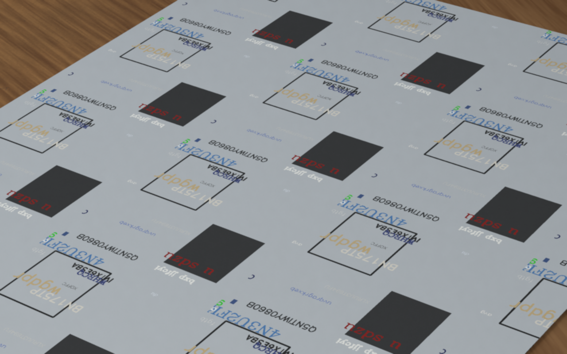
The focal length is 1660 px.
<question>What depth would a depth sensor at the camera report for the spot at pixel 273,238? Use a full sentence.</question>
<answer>The camera depth at the spot at pixel 273,238 is 0.481 metres.</answer>
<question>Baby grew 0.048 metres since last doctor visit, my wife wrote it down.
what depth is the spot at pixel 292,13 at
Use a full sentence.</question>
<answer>Measured from the camera, the spot at pixel 292,13 is 0.603 metres away.</answer>
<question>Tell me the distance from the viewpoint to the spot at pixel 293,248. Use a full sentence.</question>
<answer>The range from the camera to the spot at pixel 293,248 is 0.477 metres.</answer>
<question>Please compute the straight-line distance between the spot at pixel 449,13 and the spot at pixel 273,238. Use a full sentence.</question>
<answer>A straight line from the spot at pixel 449,13 to the spot at pixel 273,238 would be 0.152 metres long.</answer>
